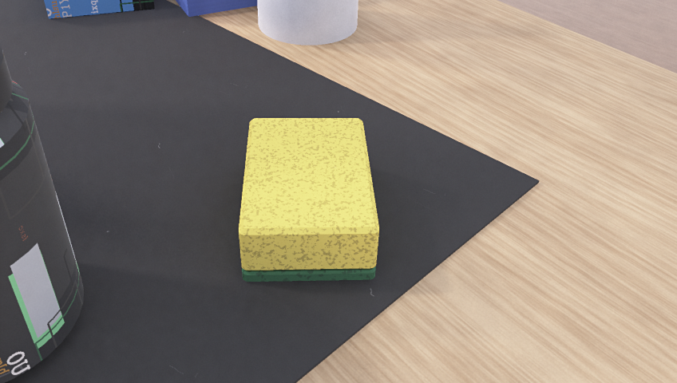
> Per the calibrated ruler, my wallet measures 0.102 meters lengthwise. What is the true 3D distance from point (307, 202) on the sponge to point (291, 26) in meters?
approximately 0.225 meters
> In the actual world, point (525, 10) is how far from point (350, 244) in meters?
approximately 2.613 meters
